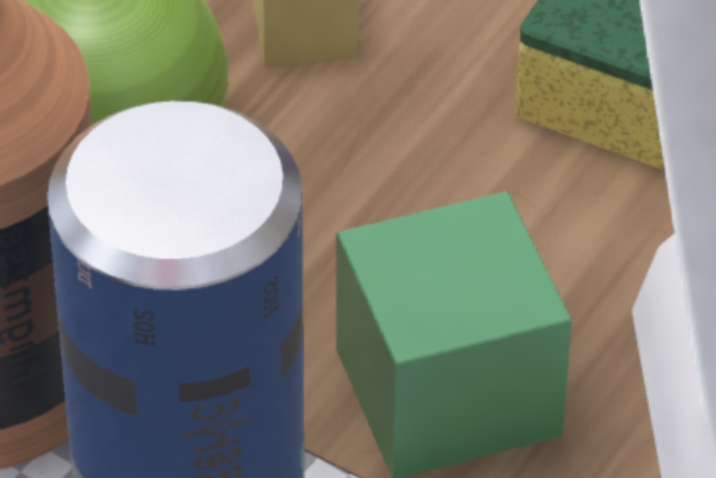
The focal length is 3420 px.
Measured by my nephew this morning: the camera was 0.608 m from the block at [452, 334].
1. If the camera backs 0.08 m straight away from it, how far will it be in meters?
That would be 0.688 m.
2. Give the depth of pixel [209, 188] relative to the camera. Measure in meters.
Depth: 0.539 m.
